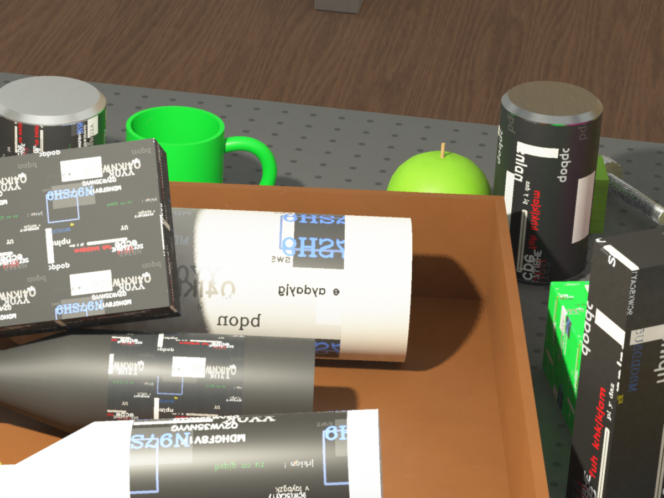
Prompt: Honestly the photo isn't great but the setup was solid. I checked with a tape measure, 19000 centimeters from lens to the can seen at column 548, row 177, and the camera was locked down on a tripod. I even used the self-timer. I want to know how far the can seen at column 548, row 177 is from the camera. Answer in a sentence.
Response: 19000 centimeters can't be right. It looks like about 149.7 centimeters.

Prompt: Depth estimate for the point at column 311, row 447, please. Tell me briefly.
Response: 113 centimeters from the camera.

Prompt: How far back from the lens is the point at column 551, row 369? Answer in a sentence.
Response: It's about 141.3 centimeters away.

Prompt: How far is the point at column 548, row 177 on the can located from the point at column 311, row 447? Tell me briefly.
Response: Around 42 centimeters.

